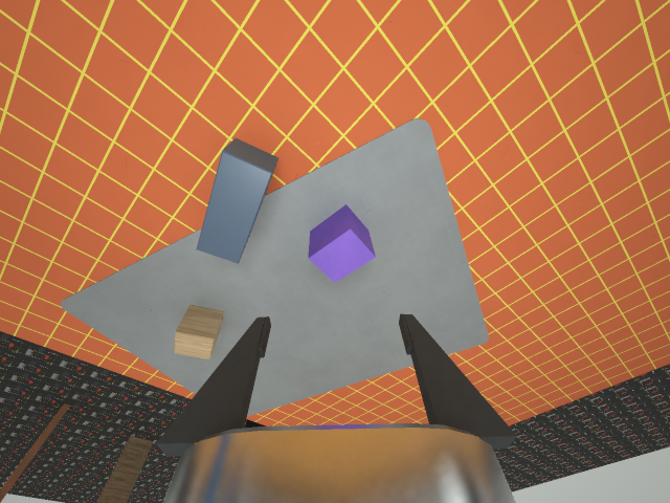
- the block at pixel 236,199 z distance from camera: 0.215 metres
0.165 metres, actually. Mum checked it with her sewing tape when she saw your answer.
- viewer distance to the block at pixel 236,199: 0.165 metres
